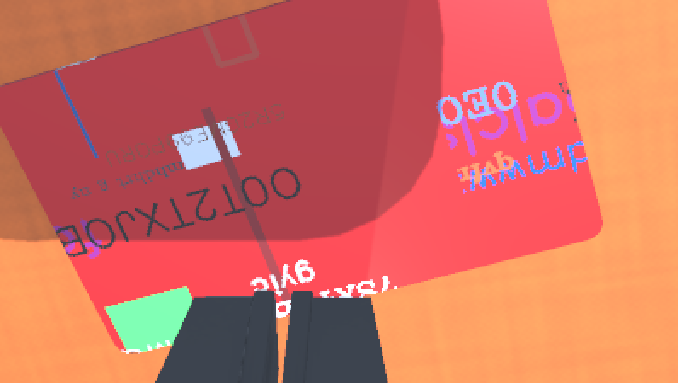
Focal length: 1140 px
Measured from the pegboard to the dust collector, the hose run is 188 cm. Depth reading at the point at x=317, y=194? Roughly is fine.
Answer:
18 cm
